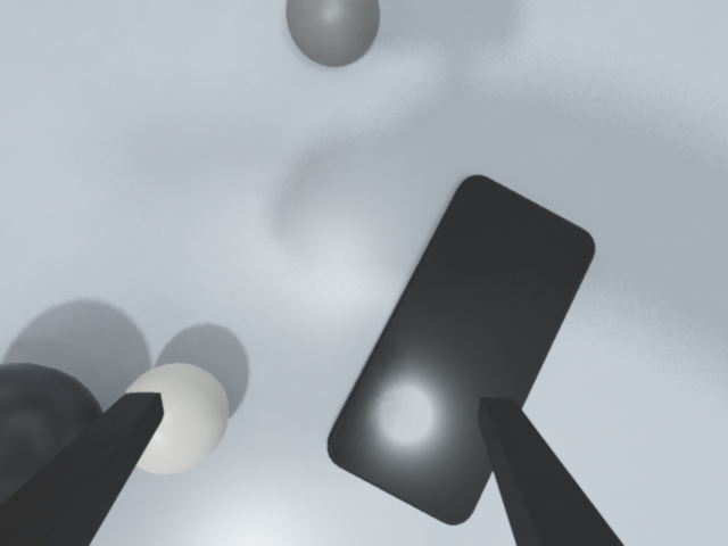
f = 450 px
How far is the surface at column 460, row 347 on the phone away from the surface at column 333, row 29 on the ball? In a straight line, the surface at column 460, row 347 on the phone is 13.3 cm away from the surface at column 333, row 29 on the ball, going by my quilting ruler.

13.3 cm

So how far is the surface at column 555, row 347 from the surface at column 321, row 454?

10.9 cm

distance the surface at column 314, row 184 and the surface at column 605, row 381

15.2 cm

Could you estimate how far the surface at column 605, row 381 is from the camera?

19.4 cm

